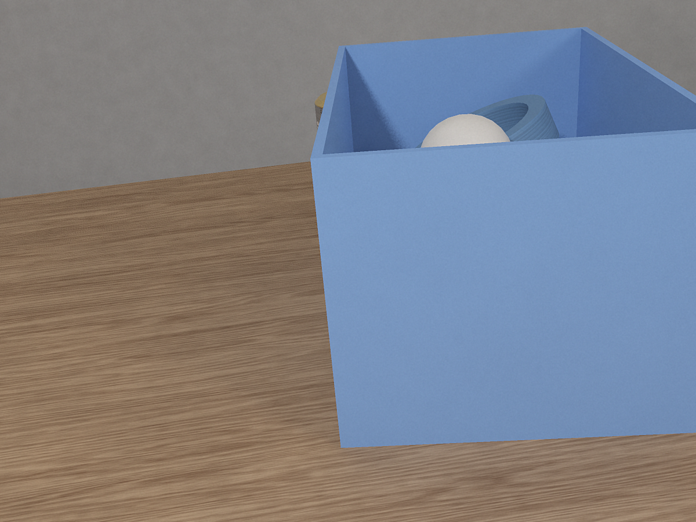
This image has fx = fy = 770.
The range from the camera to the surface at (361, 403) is 422 millimeters.
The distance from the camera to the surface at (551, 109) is 645 millimeters.
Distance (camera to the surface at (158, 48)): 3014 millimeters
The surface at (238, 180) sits 958 millimeters from the camera.
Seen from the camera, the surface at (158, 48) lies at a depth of 3014 millimeters.
